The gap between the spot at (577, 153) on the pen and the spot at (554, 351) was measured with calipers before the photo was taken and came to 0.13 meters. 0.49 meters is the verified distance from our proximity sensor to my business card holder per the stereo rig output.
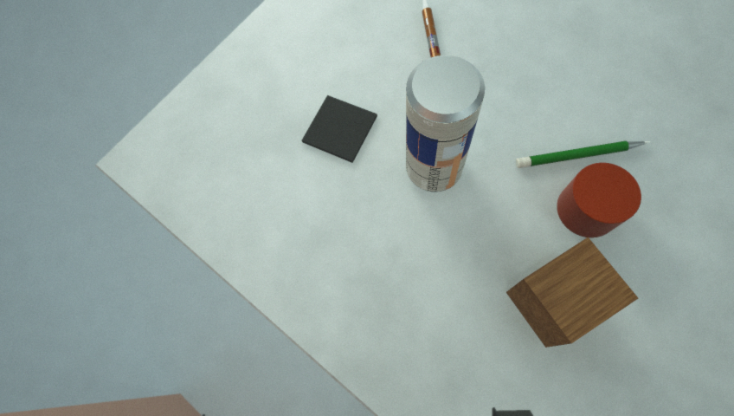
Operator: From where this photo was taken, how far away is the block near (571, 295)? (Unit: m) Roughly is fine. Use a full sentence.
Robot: The camera is separated from the block near (571, 295) by 0.24 meters.
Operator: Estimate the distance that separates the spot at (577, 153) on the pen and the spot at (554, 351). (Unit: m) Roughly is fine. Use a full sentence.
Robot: As the crow flies, the spot at (577, 153) on the pen to the spot at (554, 351) is 0.13 meters.
